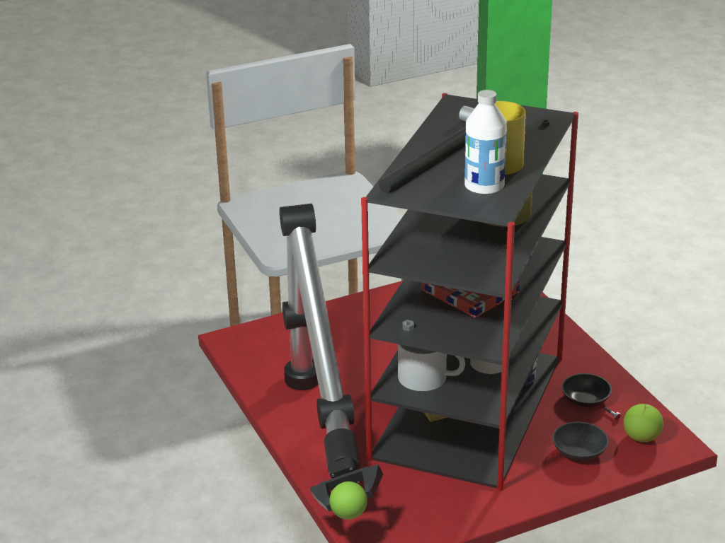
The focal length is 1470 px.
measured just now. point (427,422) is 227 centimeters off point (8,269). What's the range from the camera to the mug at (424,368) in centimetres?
266 centimeters from the camera.
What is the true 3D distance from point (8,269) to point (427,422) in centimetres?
It comes to 227 centimeters.
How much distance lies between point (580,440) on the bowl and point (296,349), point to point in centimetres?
It comes to 58 centimeters.
